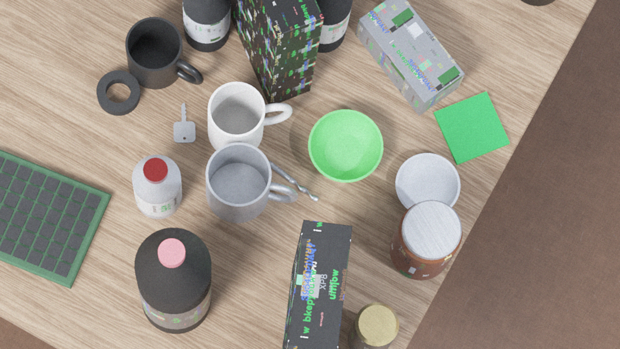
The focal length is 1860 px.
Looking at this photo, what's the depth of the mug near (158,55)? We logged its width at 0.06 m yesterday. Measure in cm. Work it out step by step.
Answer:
Actual span = 6.0 cm, as given
Edge pixels: (130, 73), (182, 45)
Apparent span = √((182 − 130)² + (73 − 45)²) = 59 px
Depth = focal length × actual span ÷ apparent span = 1860 × 6.0 ÷ 59 = 189.2 cm
